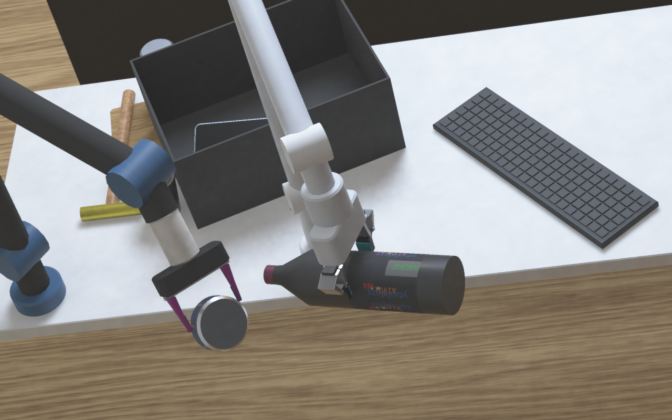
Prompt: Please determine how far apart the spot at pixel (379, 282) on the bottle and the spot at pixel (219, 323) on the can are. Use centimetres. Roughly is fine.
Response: Approx. 26 centimeters.

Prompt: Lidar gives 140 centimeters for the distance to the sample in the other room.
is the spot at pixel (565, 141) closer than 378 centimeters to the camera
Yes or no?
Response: Yes.

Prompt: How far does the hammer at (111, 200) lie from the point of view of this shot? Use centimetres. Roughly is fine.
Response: Approx. 313 centimeters.

